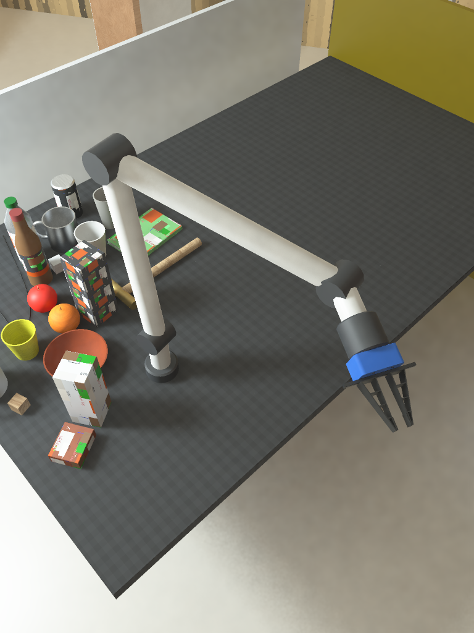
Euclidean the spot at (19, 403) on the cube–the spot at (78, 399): 177 millimetres.
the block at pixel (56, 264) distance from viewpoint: 1509 millimetres.
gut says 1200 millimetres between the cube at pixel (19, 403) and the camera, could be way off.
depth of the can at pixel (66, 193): 1584 millimetres.
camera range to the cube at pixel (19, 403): 1245 millimetres.
